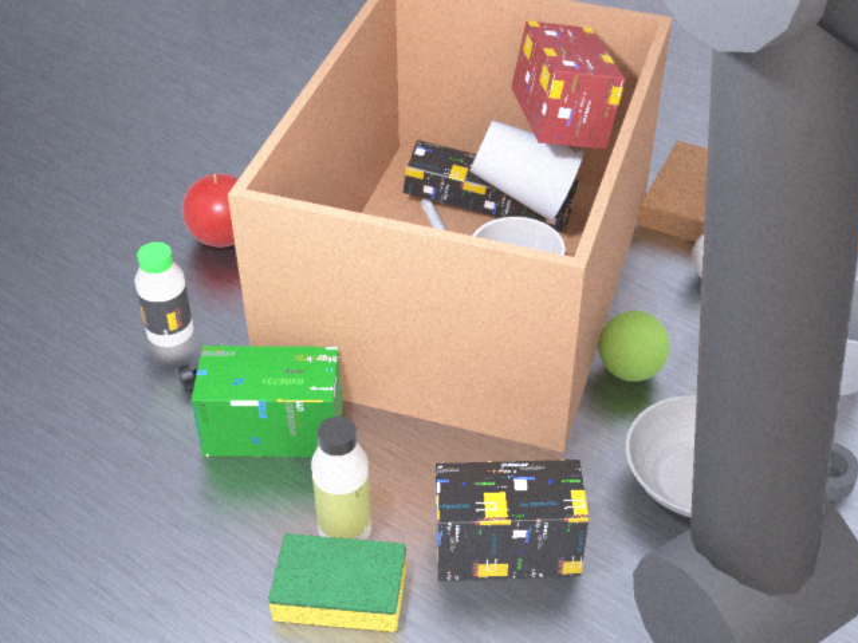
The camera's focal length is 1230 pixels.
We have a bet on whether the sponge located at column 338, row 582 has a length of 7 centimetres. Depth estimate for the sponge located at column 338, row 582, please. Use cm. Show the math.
Actual span ≈ 10.1 cm
Endpoints: (274, 576), (402, 587)
Apparent span = sqrt((402 - 274)^2 + (587 - 576)^2) = 128 px
Depth = focal length * actual span / apparent span = 1230 * 10.1 / 128 = 97.1 cm
